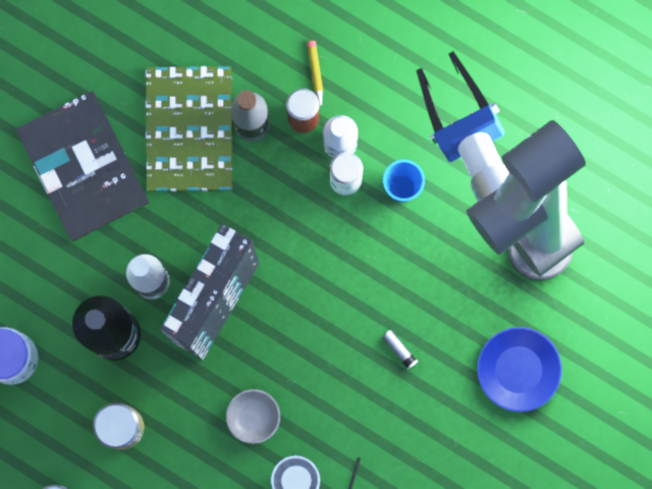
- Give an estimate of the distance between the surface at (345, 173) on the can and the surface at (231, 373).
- about 39 centimeters
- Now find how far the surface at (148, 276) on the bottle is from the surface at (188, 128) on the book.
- about 33 centimeters
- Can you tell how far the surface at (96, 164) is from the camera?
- about 360 centimeters
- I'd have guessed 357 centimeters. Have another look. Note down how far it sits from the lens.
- about 360 centimeters
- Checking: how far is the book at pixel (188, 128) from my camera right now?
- about 360 centimeters
